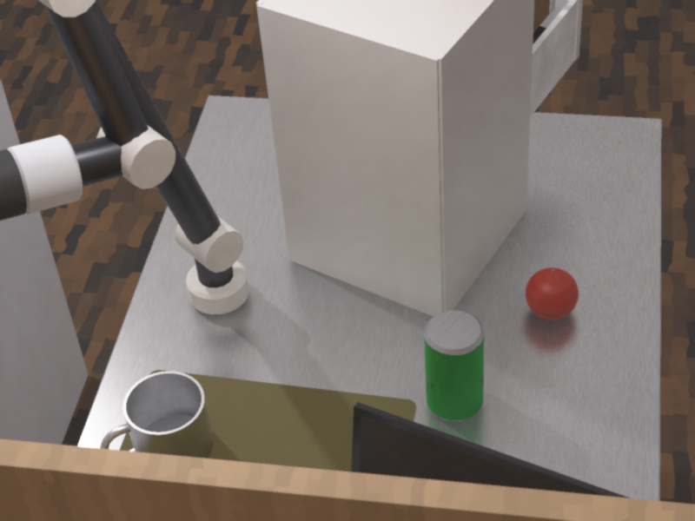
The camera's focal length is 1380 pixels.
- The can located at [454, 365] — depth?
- The can located at [454, 365] has a depth from the camera of 1.51 m.
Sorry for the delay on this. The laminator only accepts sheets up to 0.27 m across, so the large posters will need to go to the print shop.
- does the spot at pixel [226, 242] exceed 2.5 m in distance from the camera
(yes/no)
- No
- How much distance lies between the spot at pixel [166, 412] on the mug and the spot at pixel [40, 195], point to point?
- As the crow flies, the spot at pixel [166, 412] on the mug to the spot at pixel [40, 195] is 0.35 m.
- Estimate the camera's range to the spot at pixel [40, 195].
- The z-distance from the camera to the spot at pixel [40, 195] is 1.37 m.
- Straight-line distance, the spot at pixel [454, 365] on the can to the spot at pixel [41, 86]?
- Going straight from the spot at pixel [454, 365] on the can to the spot at pixel [41, 86] covers 1.98 m.
